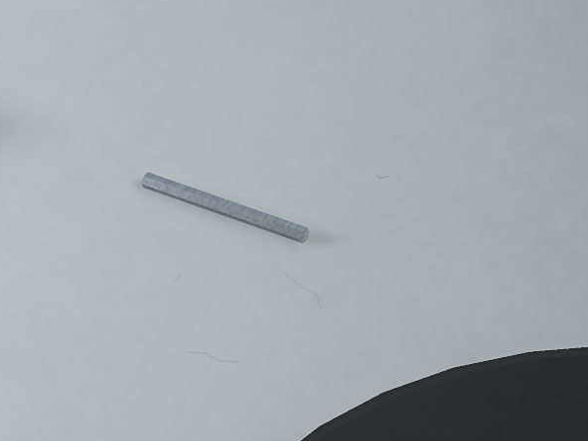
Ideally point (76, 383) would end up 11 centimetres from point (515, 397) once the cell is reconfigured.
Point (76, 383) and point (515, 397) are 13 centimetres apart.
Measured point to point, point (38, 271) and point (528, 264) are 14 centimetres apart.
